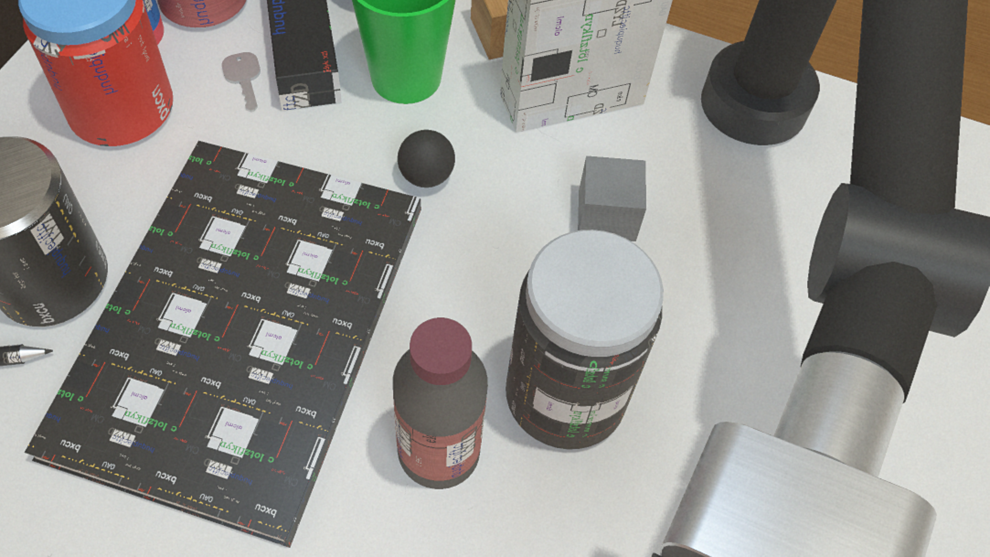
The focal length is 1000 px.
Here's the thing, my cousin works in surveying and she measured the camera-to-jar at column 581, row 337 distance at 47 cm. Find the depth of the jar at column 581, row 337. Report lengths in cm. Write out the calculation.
Distance from the camera: about 47.0 cm, as given
Answer: 47.0 cm
